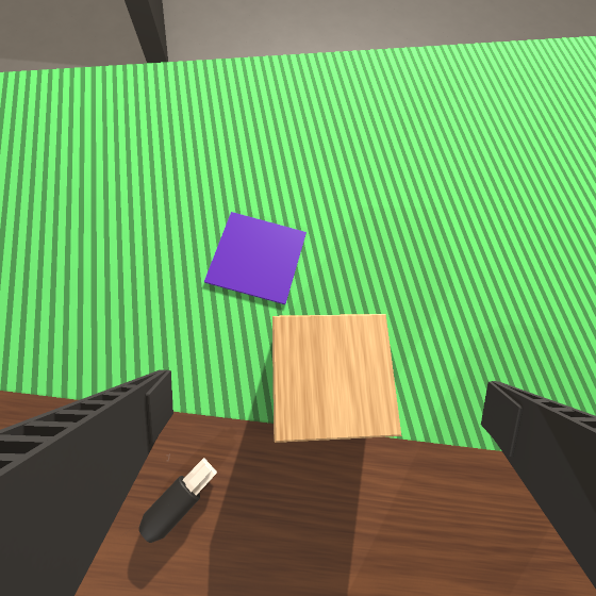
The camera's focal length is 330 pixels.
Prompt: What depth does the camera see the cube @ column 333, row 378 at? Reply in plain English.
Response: Its depth is about 163mm.

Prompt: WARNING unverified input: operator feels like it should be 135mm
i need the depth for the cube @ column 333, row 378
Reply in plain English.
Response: Maybe 163mm.

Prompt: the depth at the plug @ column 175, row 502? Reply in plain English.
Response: Close to 181mm.

